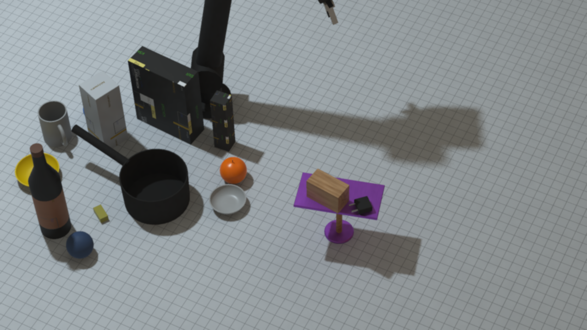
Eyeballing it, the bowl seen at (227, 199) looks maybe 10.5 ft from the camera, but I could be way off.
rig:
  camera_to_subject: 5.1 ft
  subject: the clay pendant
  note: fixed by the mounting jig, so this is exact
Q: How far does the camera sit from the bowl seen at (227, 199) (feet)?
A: 11.3
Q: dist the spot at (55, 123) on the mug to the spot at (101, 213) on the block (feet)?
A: 0.9
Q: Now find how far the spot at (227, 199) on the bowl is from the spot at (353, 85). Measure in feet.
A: 1.7
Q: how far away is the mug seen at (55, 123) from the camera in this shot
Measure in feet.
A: 11.5
